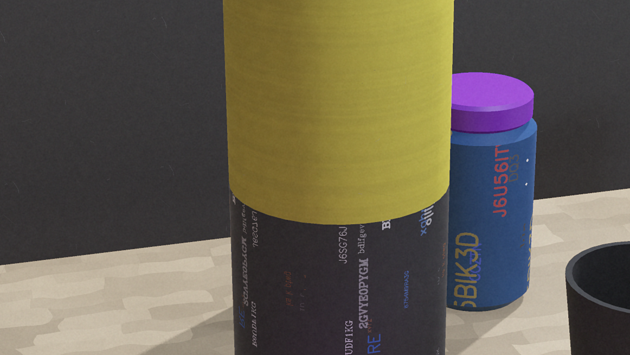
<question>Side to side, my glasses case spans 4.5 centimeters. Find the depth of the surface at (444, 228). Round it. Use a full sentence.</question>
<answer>The surface at (444, 228) is at a depth of 62 centimeters.</answer>
